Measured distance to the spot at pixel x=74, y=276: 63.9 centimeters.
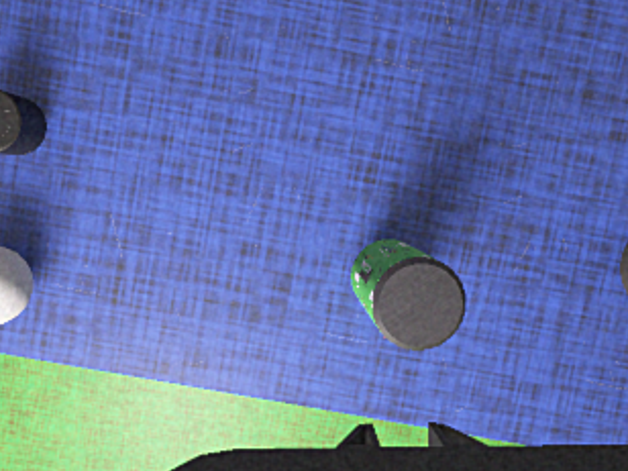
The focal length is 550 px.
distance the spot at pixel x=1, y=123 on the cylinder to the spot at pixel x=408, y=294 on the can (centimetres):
44.1
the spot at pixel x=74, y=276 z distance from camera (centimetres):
63.9
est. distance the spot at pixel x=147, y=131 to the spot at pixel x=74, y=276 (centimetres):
19
